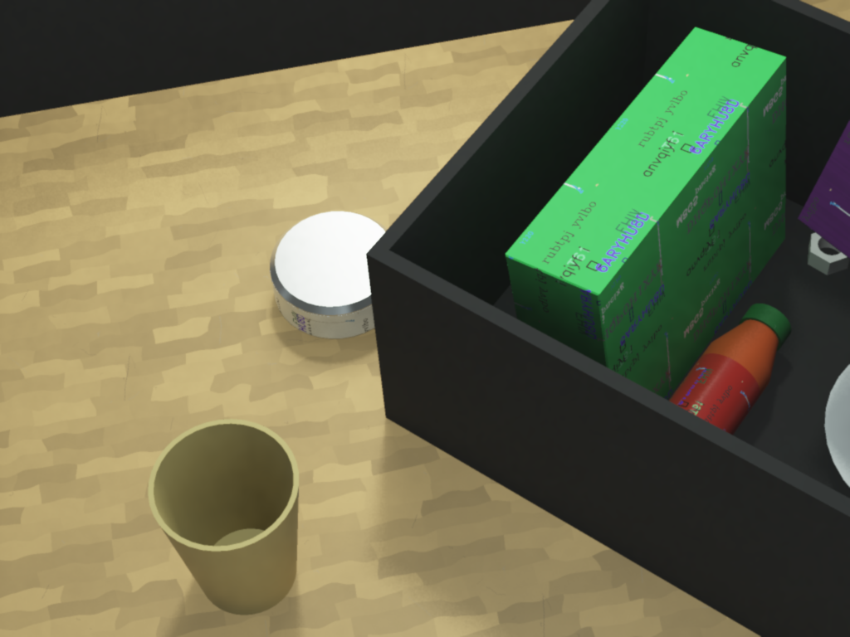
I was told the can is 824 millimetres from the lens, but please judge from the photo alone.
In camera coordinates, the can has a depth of 1107 millimetres.
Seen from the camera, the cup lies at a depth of 1019 millimetres.
